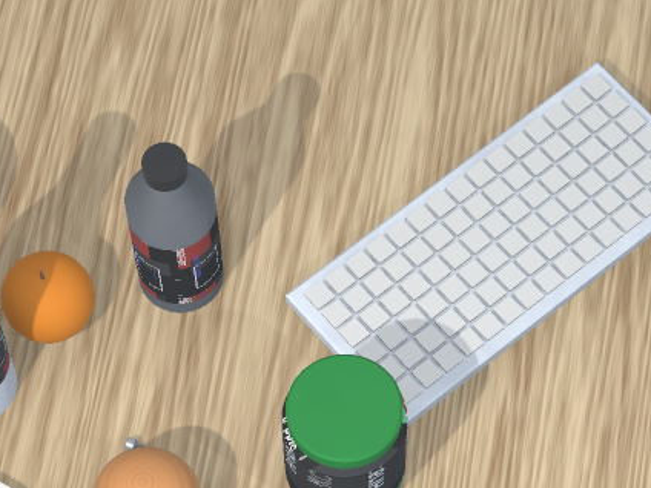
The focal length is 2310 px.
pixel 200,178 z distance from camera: 1.55 meters
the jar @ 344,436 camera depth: 1.49 meters
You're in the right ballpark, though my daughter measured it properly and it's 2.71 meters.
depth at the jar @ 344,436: 2.71 meters
